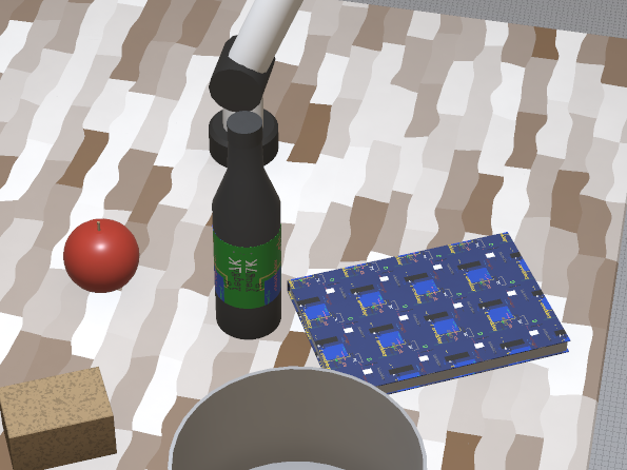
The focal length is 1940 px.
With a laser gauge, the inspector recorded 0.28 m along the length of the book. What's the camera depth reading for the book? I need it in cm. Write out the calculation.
Real size ~ 28.0 cm (your figure)
Edge pixels: (311, 343), (541, 292)
Size in the image = sqrt((541 - 311)**2 + (343 - 292)**2) = 236 px
Distance = focal length * real size / size in the image = 1940 * 28.0 / 236 = 230.2 cm
